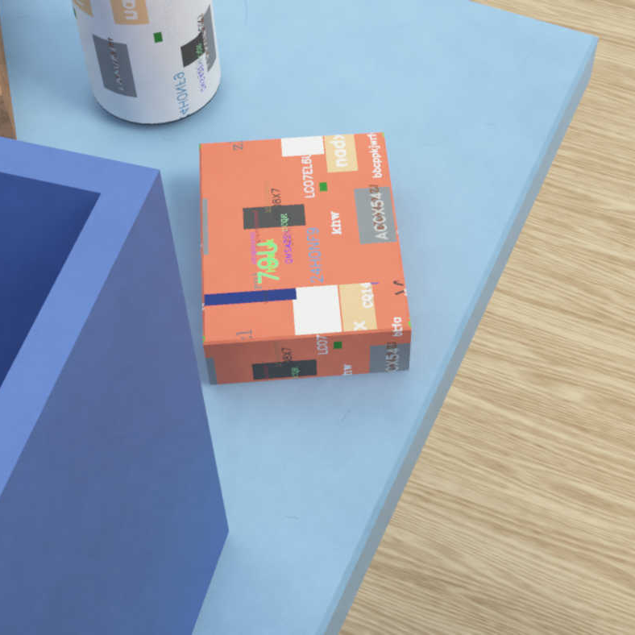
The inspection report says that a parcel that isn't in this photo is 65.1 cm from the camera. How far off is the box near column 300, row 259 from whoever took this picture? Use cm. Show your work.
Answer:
Actual size ~ 6.9 cm
Edges: (201, 264), (400, 250)
Apparent size = sqrt((400 - 201)**2 + (264 - 250)**2) = 199 px
Focal length ~ 1220 px
Distance from the camera = focal length * actual size / apparent size = 1220 * 6.9 / 199 = 42.3 cm
